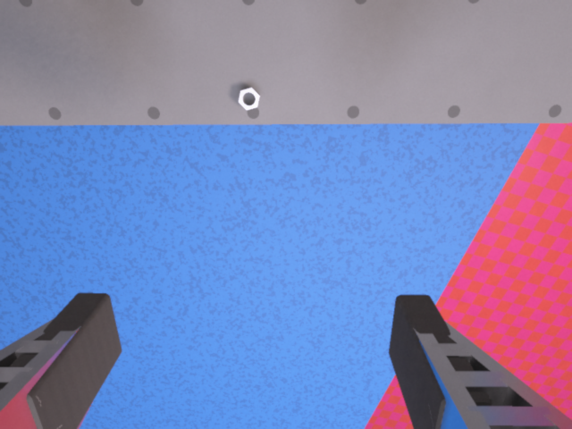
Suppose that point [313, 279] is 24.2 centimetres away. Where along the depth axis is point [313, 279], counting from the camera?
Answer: Depth: 24.2 centimetres.
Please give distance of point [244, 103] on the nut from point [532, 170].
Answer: 127.5 centimetres
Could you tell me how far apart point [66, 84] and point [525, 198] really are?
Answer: Straight line: 136.7 centimetres.
